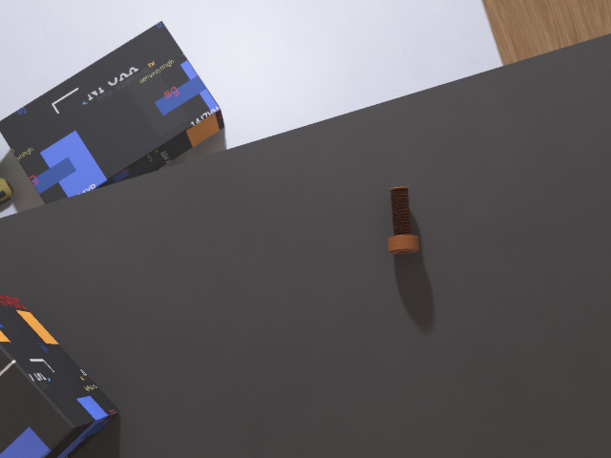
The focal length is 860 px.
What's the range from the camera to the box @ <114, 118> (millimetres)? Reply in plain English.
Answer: Relative to the camera, the box @ <114, 118> sits at a depth of 713 mm.
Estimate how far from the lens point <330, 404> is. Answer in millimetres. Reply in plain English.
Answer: Measured from the camera, point <330, 404> is 353 mm away.
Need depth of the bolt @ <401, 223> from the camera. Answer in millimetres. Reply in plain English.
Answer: Relative to the camera, the bolt @ <401, 223> sits at a depth of 355 mm.
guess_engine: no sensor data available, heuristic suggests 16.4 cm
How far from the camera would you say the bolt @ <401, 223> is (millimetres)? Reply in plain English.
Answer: Seen from the camera, the bolt @ <401, 223> lies at a depth of 355 mm.
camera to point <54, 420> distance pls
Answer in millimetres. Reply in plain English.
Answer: Relative to the camera, point <54, 420> sits at a depth of 272 mm.
